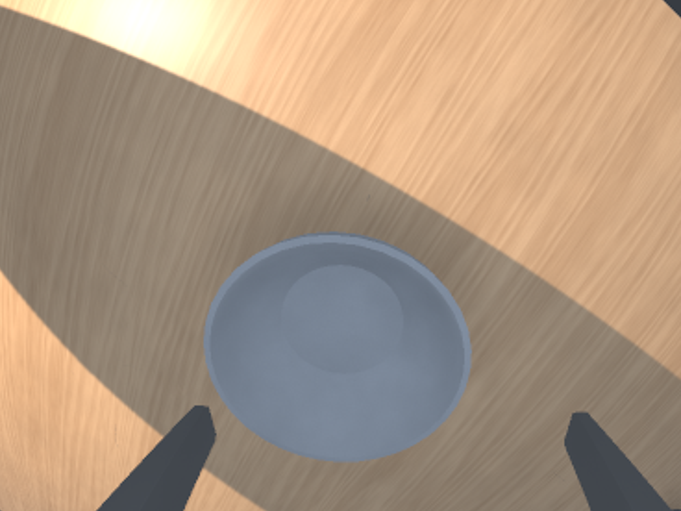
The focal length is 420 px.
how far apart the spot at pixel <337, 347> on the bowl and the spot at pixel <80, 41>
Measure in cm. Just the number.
22
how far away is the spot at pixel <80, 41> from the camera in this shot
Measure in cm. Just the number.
17.9
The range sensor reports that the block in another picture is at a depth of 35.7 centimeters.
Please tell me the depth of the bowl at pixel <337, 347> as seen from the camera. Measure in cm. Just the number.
22.1
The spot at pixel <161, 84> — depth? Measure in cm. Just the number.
18.6
